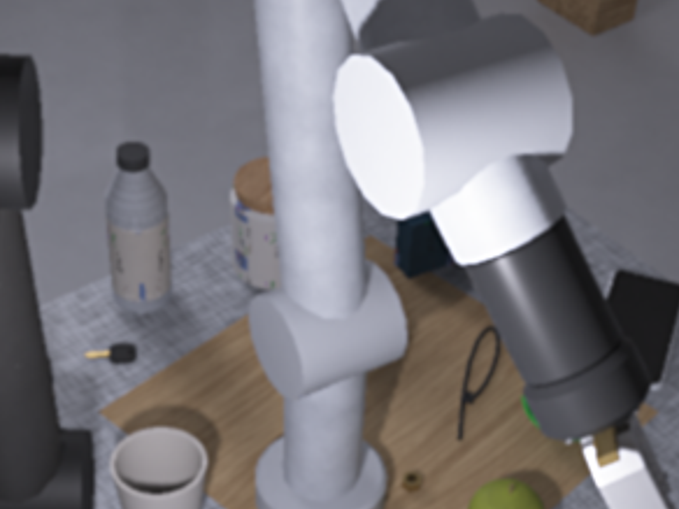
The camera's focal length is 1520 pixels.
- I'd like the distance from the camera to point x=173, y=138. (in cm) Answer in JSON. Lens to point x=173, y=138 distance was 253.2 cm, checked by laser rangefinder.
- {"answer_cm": 253.2}
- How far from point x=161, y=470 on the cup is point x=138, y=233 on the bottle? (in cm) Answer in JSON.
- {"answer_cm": 21.1}
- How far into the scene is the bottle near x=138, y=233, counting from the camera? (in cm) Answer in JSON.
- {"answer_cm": 115.4}
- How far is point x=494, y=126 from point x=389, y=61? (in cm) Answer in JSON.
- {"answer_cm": 4.9}
